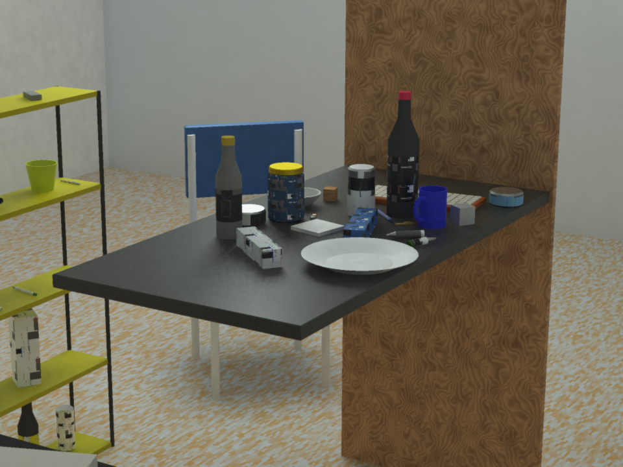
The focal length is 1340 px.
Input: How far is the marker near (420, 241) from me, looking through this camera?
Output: about 3 m
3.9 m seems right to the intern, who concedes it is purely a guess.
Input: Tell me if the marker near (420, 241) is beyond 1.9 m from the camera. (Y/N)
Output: Y
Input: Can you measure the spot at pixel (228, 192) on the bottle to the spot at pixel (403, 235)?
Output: about 0.4 m
